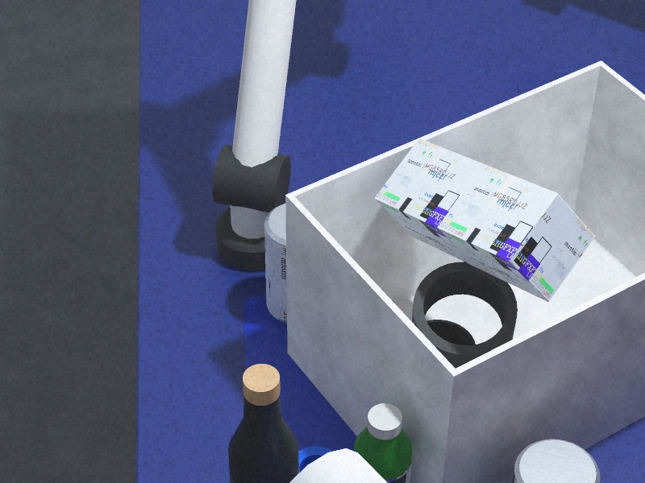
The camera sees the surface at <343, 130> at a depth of 1.77 meters.
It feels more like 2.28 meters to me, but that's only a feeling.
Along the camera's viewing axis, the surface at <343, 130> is 1.77 meters out.
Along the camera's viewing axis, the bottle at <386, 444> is 1.28 meters out.
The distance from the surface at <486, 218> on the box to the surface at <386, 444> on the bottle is 0.22 meters.
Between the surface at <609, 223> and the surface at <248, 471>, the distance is 0.56 meters.
